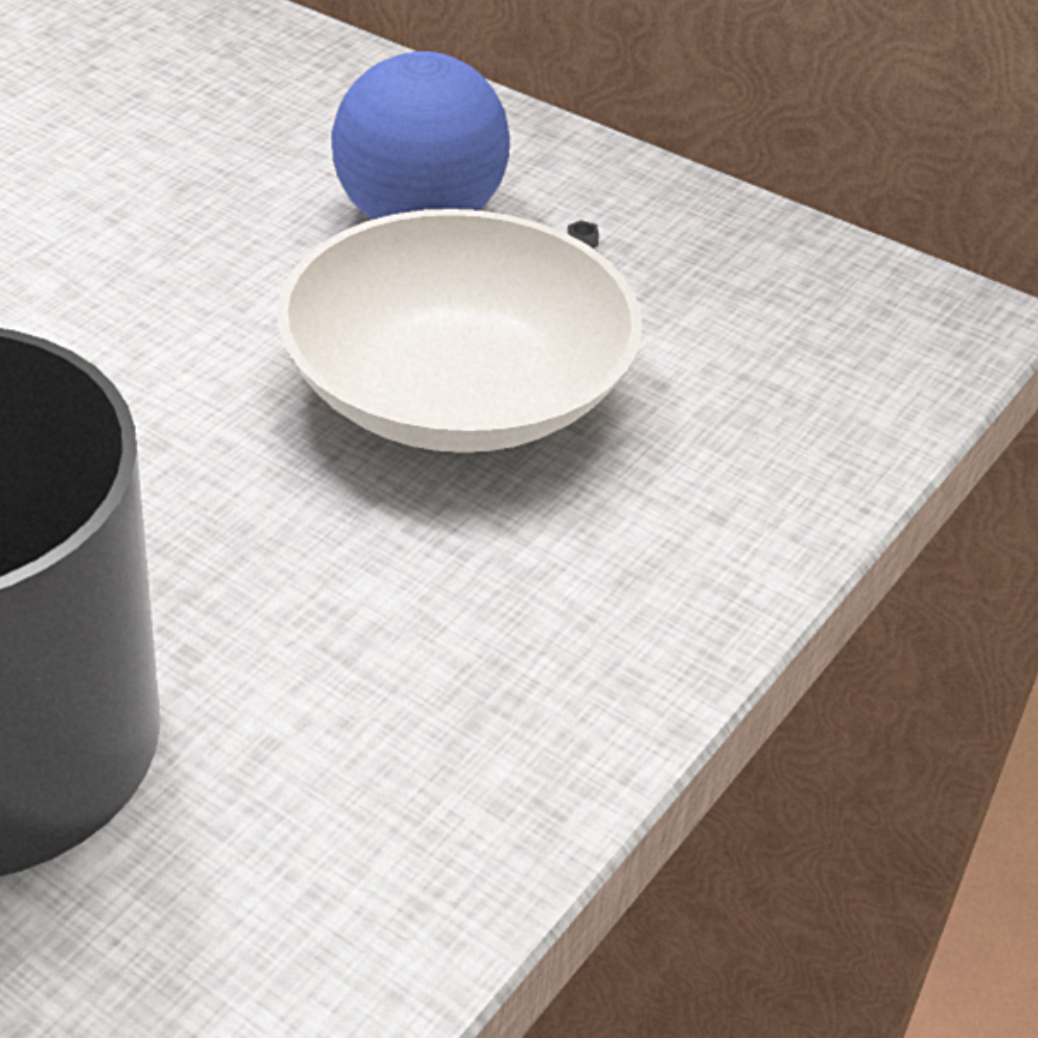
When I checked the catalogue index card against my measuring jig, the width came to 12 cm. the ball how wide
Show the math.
Distance from the camera ≈ 59.6 cm
Edge pixels: (332, 140), (506, 125)
Apparent size = √((506 − 332)² + (140 − 125)²) = 175 px
Focal length ≈ 1930 px
Actual size = distance from the camera × apparent size ÷ focal length = 59.6 × 175 ÷ 1930 = 5.4 cm
